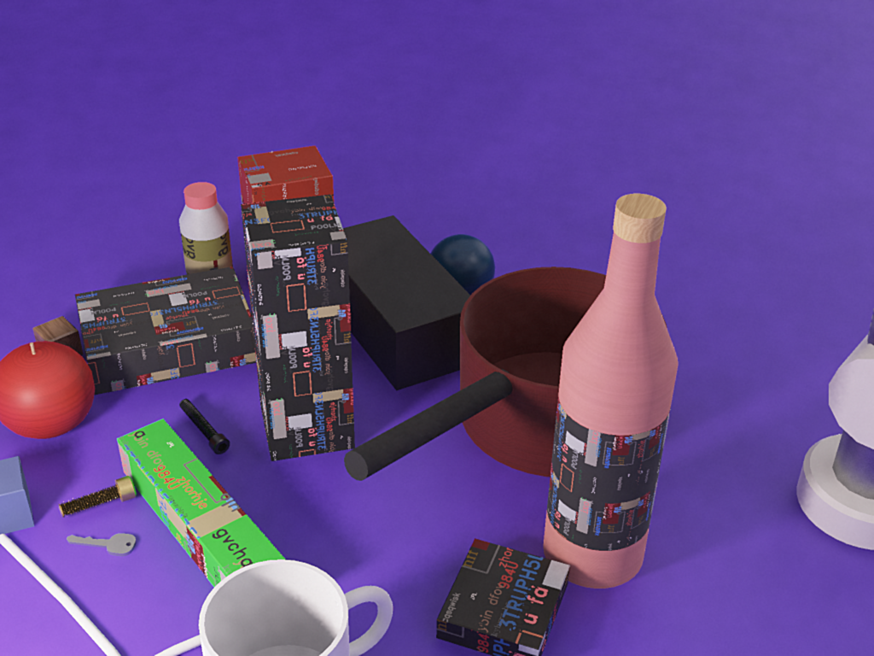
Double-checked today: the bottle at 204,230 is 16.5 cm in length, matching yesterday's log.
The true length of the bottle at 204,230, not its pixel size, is 16.5 cm.
